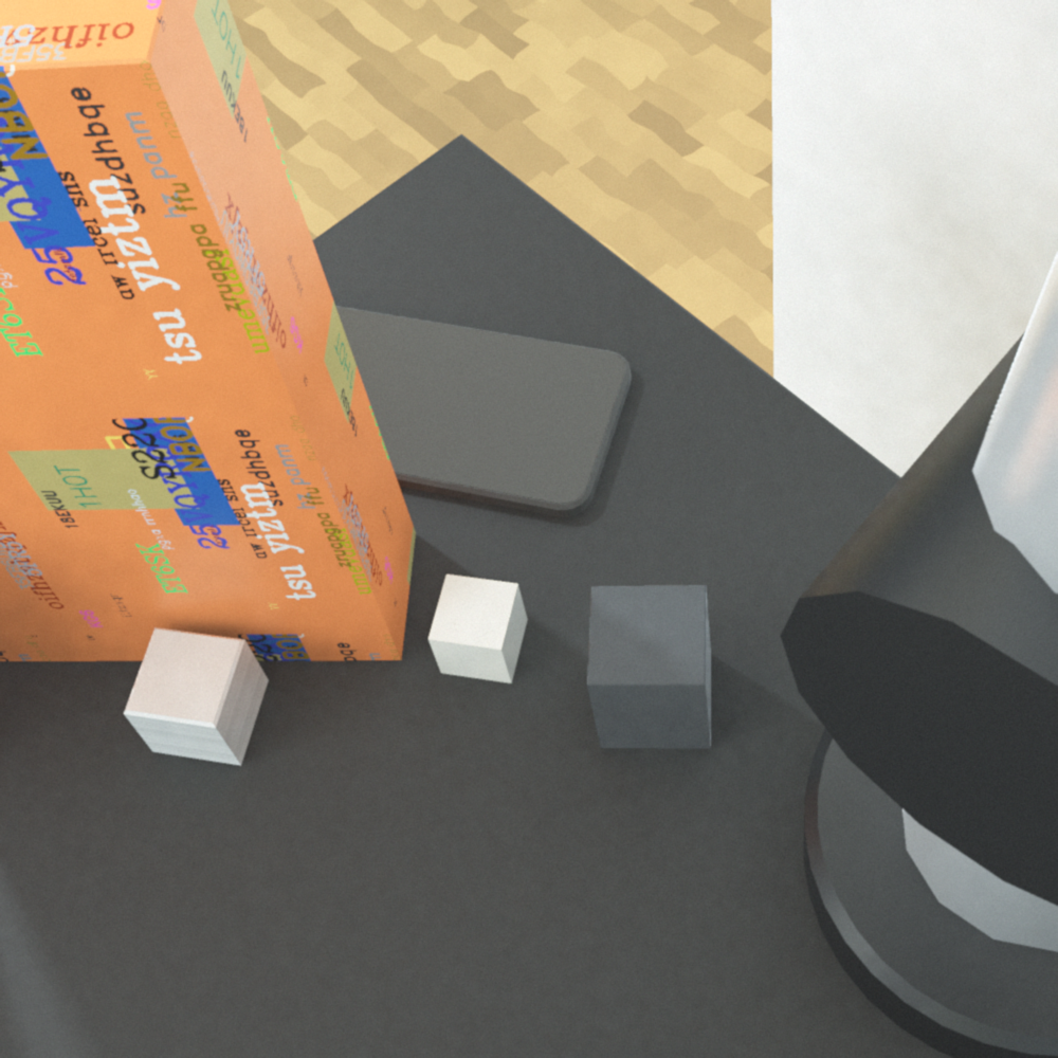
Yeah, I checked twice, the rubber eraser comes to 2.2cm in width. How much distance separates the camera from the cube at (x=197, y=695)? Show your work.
Physical size ≈ 4.4 cm
Opposite edges: (138, 676), (257, 714)
Apparent size = √((257 - 138)² + (714 - 676)²) = 125 px
Focal length ≈ 1680 px
Distance from the camera = focal length × physical size / apparent size = 1680 × 4.4 / 125 = 59.1 cm
